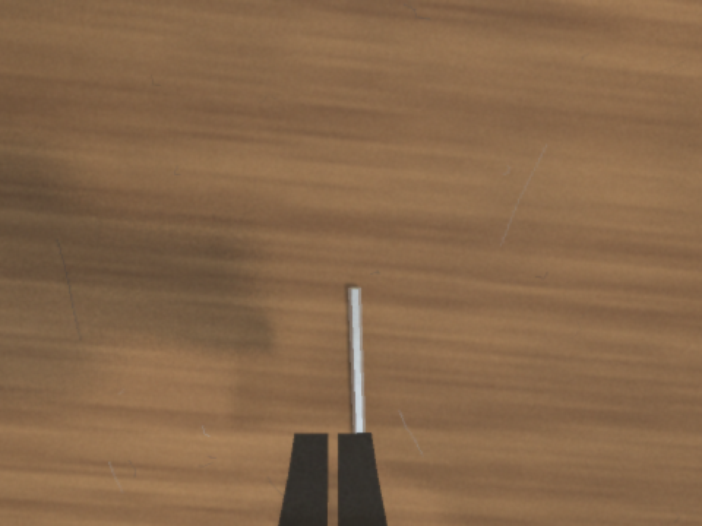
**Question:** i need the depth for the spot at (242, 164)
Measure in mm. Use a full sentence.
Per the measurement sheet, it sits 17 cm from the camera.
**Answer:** The distance between the lens and the spot at (242, 164) is 170 mm.

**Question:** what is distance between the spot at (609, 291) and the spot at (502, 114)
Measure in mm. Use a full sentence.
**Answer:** A string stretched from the spot at (609, 291) to the spot at (502, 114) would measure 74 mm.

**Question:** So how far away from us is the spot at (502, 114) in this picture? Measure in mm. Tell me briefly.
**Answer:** The spot at (502, 114) sits 171 mm from the camera.

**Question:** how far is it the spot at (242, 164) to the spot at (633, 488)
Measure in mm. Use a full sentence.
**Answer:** Between the spot at (242, 164) and the spot at (633, 488), the distance is 187 mm.

